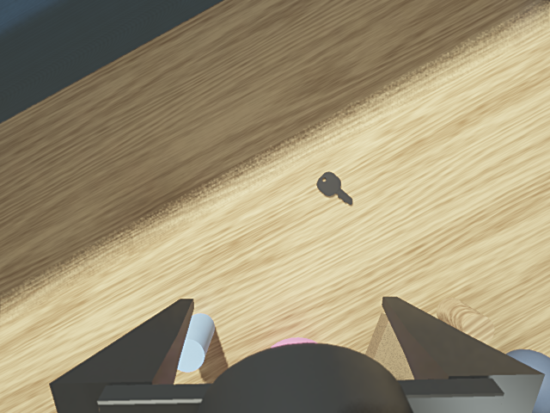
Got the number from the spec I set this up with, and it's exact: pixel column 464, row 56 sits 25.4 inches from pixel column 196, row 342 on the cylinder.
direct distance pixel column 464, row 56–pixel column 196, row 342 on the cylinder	25.4 inches
